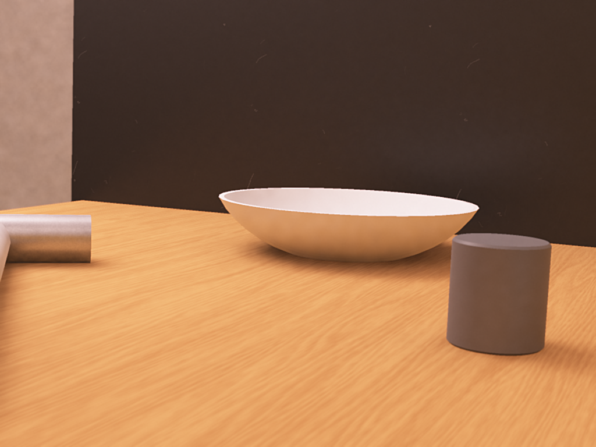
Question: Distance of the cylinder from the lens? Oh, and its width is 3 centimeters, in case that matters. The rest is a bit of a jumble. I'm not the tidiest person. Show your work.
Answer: Physical span = 3.0 cm (as stated)
Opposite edges: (448, 291), (547, 297)
Apparent span = √((547 − 448)² + (297 − 291)²) = 99 px
Focal length ≈ 990 px
Depth = focal length × physical span ÷ apparent span = 990 × 3.0 ÷ 99 = 30.0 cm
